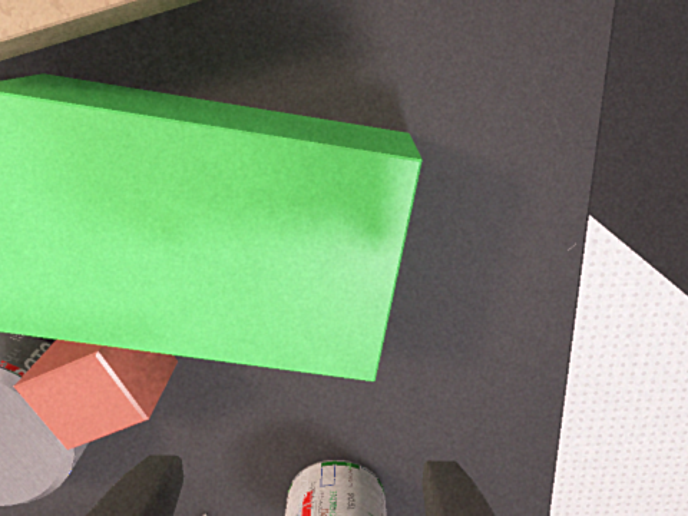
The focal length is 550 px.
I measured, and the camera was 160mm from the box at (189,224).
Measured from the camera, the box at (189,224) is 160mm away.
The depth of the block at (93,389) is 188mm.
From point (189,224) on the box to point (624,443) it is 1144mm.
